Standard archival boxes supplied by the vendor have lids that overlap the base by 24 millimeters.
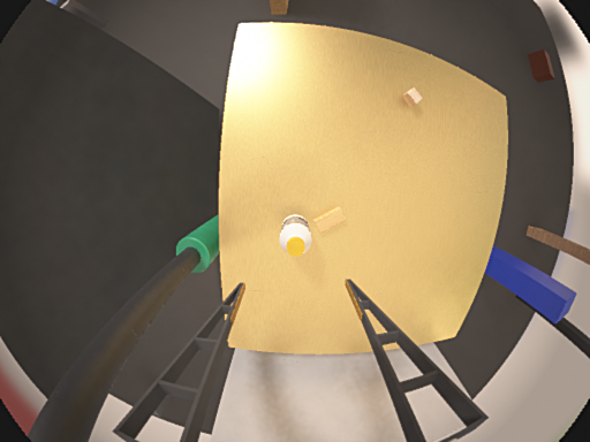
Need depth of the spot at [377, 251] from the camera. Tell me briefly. That's 469 millimeters.
